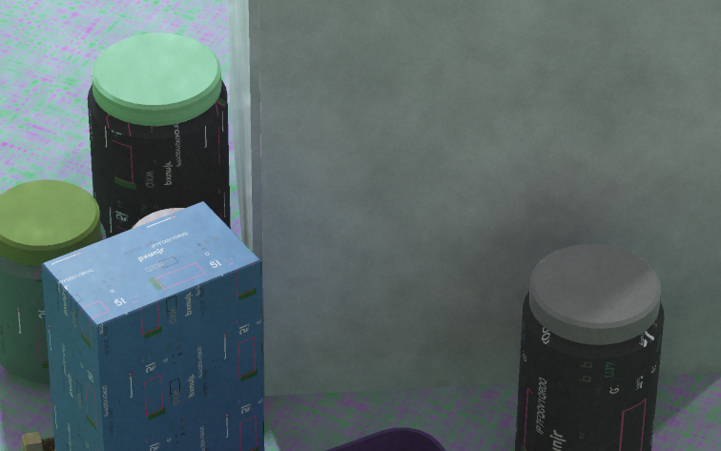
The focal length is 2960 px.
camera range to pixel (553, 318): 153 cm
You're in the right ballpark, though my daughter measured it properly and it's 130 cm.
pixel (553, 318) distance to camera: 130 cm
